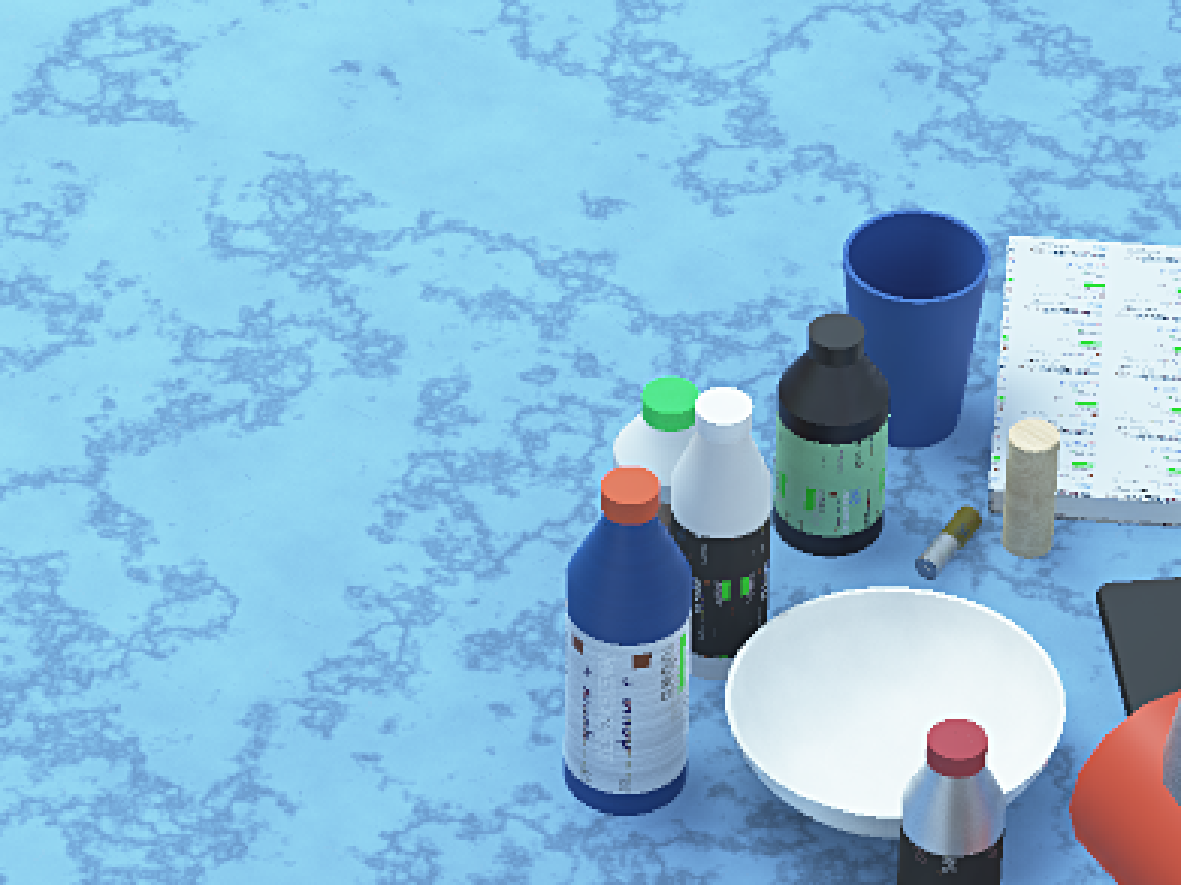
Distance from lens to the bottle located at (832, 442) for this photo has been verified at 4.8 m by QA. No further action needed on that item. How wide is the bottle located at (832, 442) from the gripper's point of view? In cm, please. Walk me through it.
Depth: about 480.0 cm (as stated)
Edges: (776, 432), (885, 437)
Apparent size = sqrt((885 - 776)^2 + (437 - 432)^2) = 109 px
Focal length: about 7040 px
Actual size = depth * apparent size / focal length = 480.0 * 109 / 7040 = 7.4 cm
